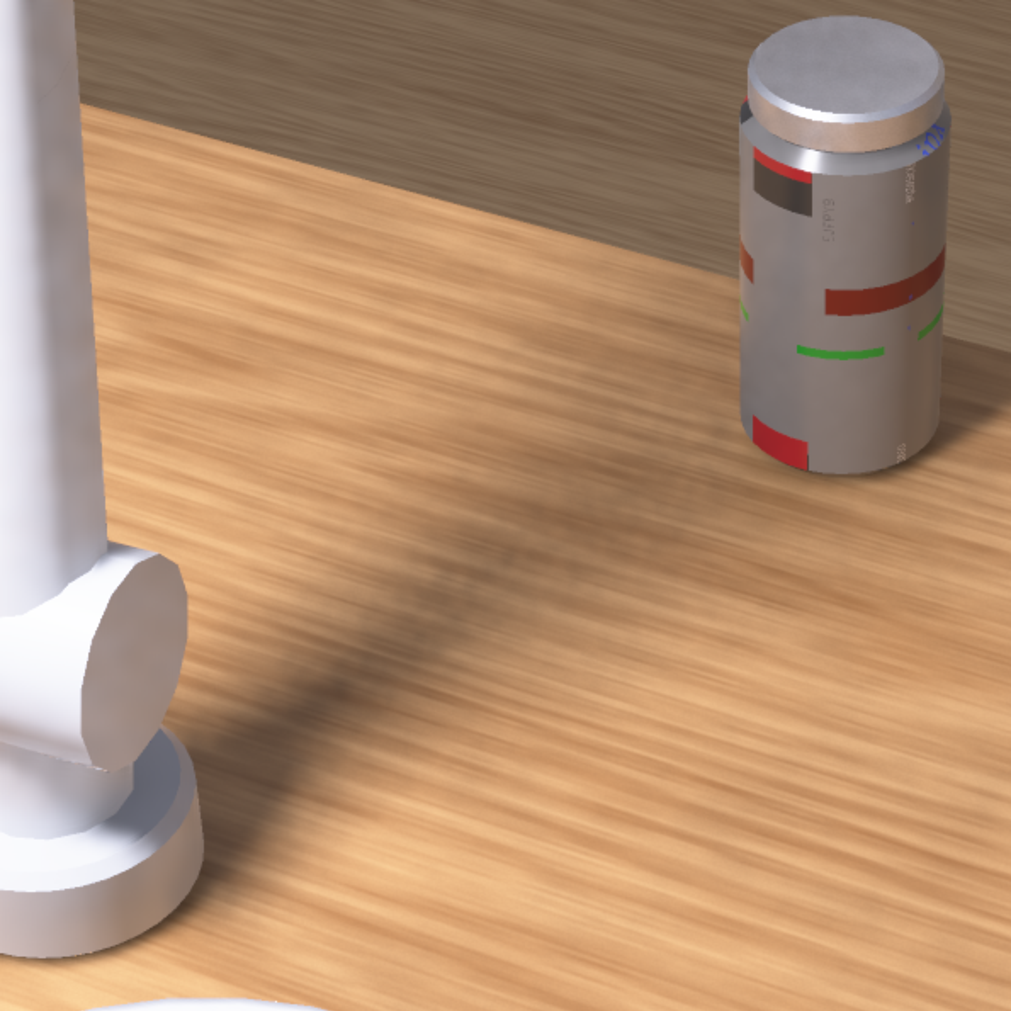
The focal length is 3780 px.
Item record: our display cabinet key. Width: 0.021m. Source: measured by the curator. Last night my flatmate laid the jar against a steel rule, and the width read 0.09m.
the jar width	0.09m.
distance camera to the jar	1.63m.
